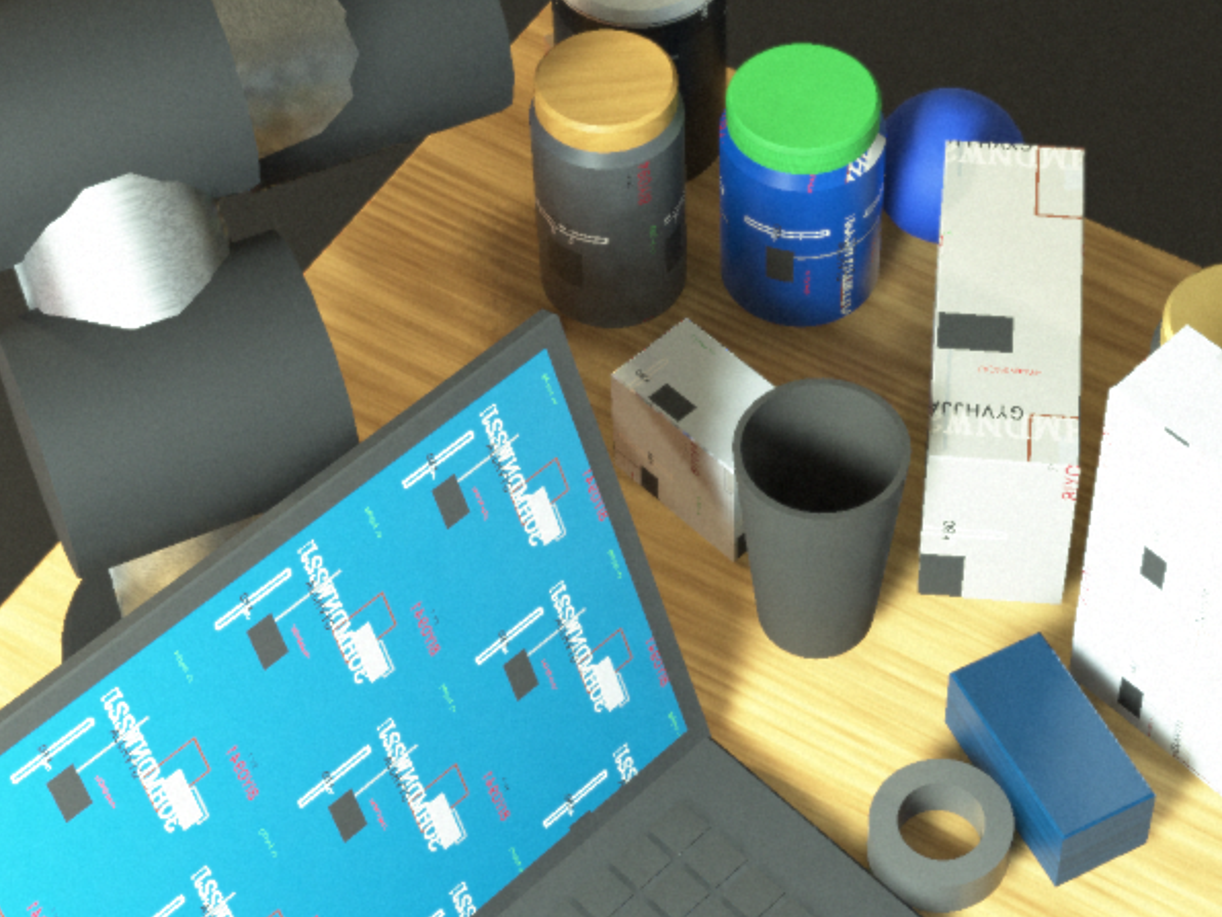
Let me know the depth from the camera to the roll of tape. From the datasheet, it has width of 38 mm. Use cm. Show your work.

Actual size ≈ 3.8 cm (from the question)
Edges: (868, 835), (1011, 835)
Size in the image = 1011 − 868 = 143 px
Focal length ≈ 3050 px
Distance from the camera = focal length × actual size / size in the image = 3050 × 3.8 / 143 = 81.0 cm
